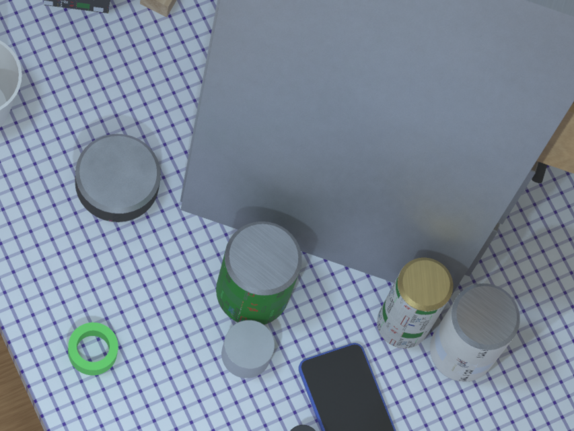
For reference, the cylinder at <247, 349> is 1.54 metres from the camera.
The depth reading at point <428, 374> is 1.58 metres.
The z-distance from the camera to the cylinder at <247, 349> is 1.54 metres.
